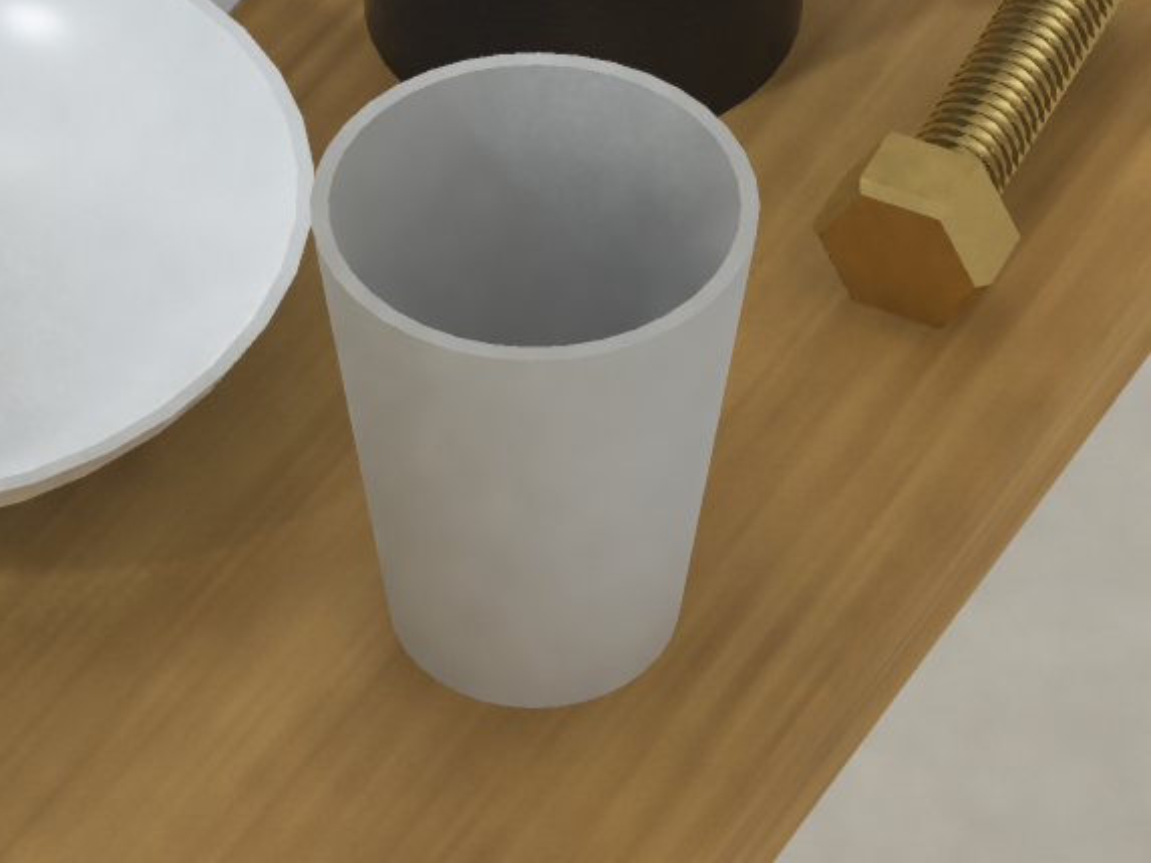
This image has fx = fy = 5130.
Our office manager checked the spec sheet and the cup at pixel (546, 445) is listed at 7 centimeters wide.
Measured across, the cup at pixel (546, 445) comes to 7 centimeters.
